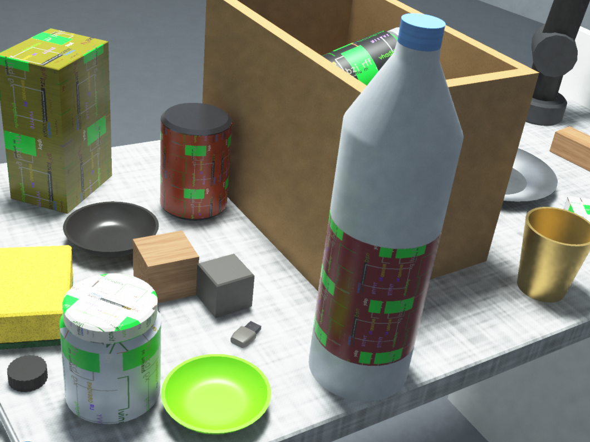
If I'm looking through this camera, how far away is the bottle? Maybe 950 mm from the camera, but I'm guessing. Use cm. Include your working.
Real size ≈ 8.4 cm
Endpoints: (332, 197), (444, 216)
Size in the image = √((444 − 332)² + (216 − 197)²) = 114 px
Focal length ≈ 770 px
Depth = focal length × real size ÷ size in the image = 770 × 8.4 ÷ 114 = 56.7 cm
